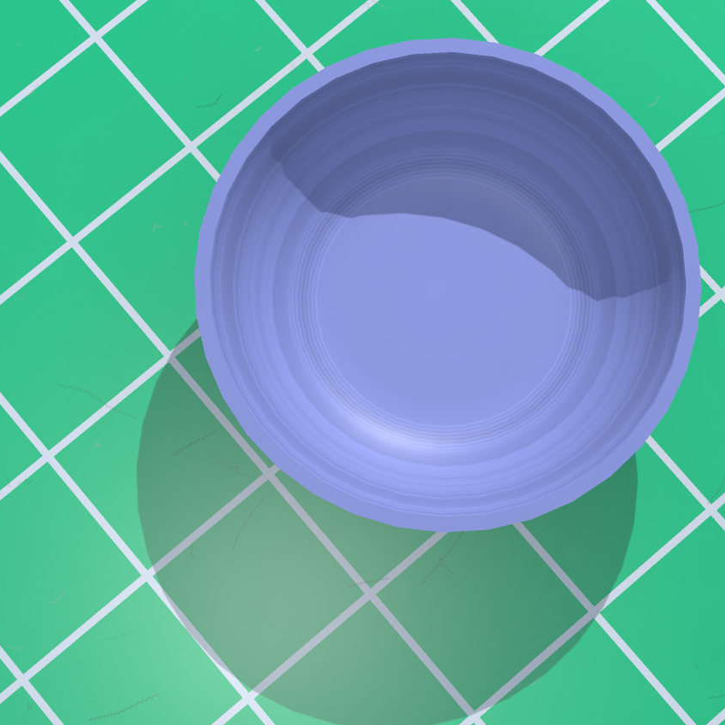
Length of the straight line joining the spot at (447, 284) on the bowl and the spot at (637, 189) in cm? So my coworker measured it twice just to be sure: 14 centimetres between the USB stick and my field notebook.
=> 4 centimetres
